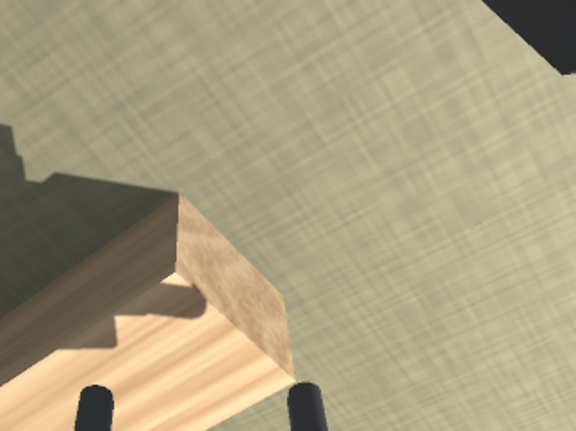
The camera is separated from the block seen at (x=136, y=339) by 16.4 centimeters.
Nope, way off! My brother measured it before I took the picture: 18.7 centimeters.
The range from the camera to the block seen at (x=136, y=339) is 18.7 centimeters.
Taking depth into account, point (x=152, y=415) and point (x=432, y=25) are 13.6 centimeters apart.
